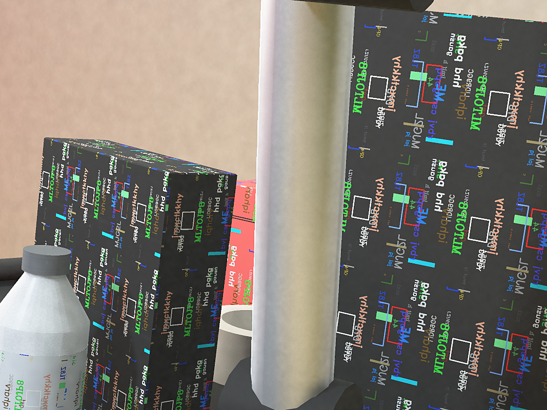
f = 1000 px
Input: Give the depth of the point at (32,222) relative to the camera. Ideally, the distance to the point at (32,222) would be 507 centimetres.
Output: 415.3 centimetres.
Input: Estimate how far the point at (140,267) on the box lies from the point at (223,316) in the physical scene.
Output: 27.8 centimetres.
